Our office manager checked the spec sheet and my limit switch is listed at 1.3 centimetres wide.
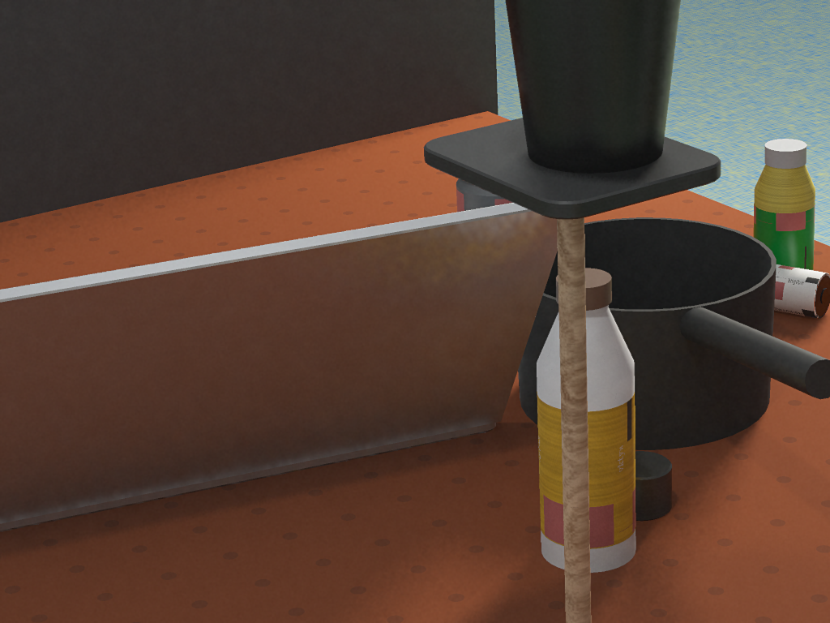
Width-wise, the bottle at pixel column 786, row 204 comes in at 4.4 centimetres.
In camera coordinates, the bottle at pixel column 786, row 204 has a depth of 149.5 centimetres.
